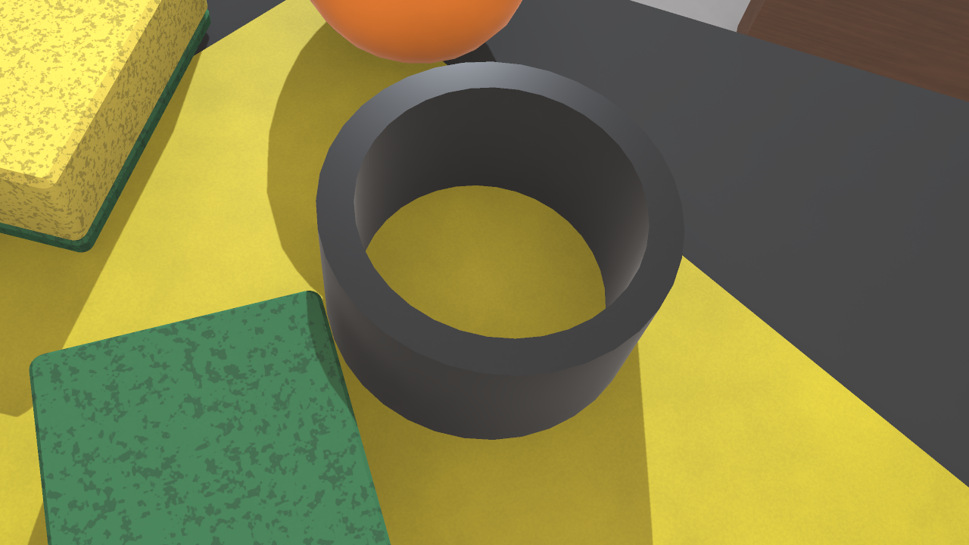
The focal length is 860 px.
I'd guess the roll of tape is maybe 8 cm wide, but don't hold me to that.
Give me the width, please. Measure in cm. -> Around 9 cm.
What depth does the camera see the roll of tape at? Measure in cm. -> Around 26 cm.
